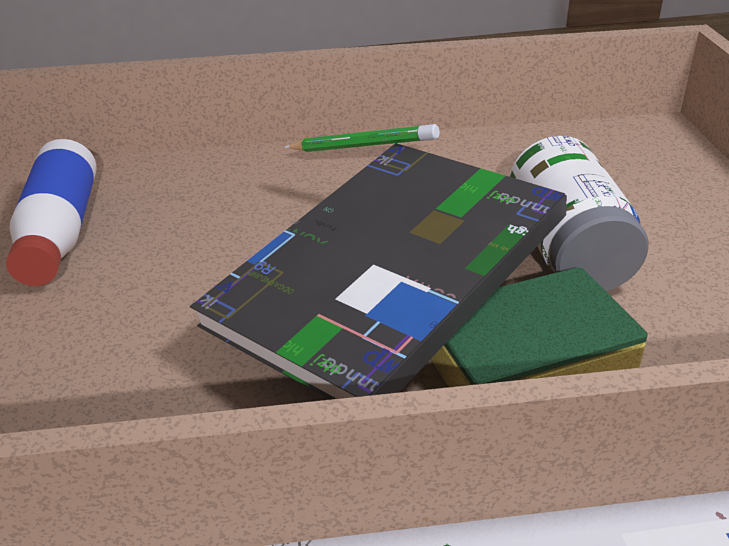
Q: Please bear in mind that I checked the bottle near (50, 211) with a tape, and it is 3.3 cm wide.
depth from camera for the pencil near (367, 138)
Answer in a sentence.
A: The pencil near (367, 138) sits 44 cm from the camera.
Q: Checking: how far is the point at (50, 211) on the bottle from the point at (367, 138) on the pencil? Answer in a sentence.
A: The Euclidean distance from the point at (50, 211) on the bottle to the point at (367, 138) on the pencil measures 16.9 cm.
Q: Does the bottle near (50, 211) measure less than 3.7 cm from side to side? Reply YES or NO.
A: YES
